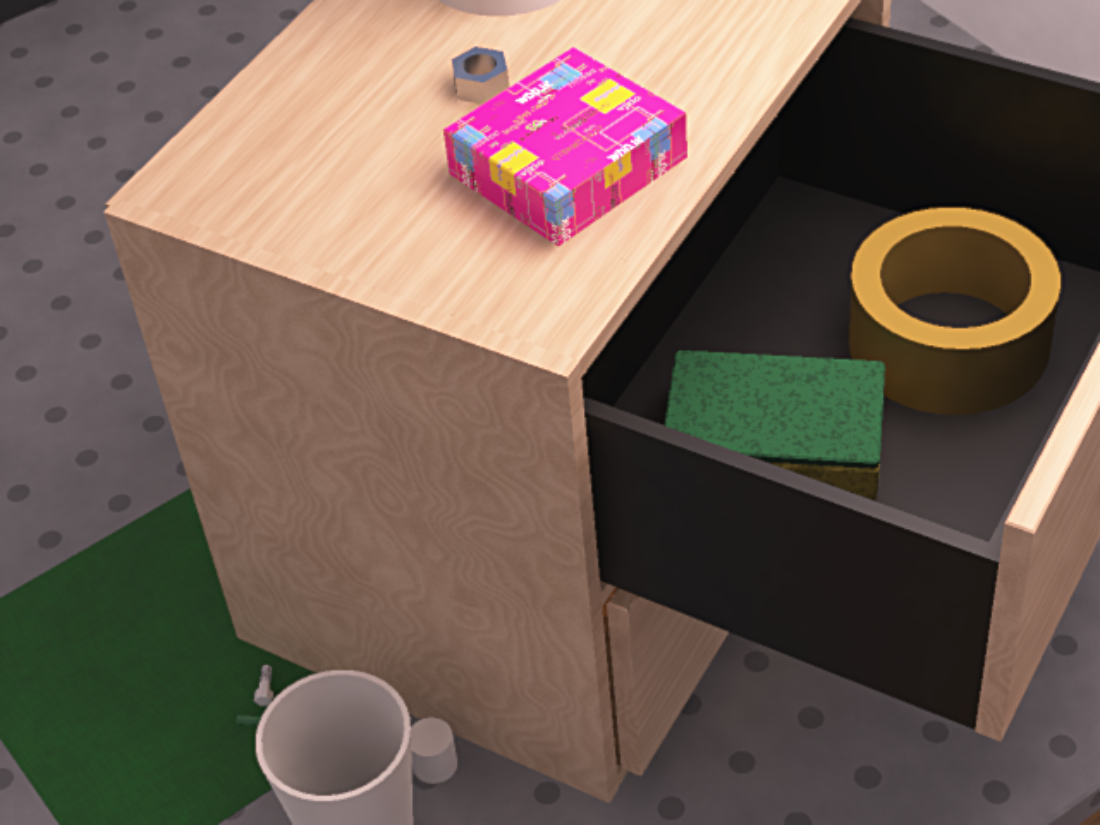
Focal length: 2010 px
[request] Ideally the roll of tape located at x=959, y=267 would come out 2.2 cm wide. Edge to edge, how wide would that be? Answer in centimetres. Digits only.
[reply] 10
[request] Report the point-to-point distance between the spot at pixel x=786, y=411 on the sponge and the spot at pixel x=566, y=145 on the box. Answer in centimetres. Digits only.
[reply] 18.5
